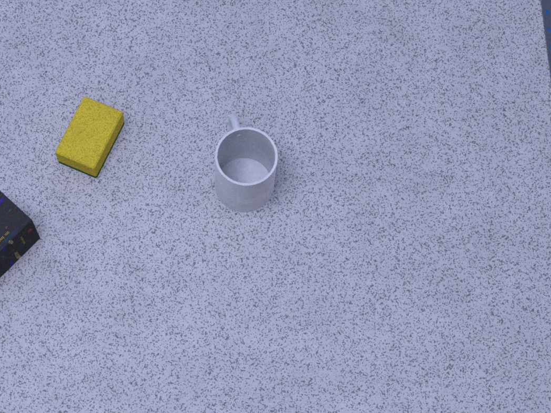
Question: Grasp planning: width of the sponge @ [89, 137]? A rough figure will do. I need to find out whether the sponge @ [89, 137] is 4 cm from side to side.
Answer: roughly 6 cm

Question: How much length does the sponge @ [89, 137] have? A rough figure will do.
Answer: It comes to about 9 cm.

